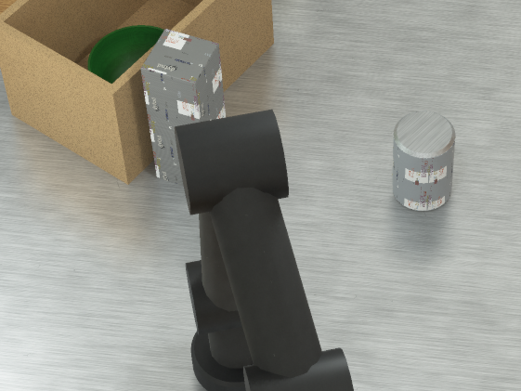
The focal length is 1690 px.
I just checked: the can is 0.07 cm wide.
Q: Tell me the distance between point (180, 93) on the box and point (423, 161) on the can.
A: 0.3 m
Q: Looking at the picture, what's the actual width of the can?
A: 0.07 cm can't be right. It looks like about 0.07 m.
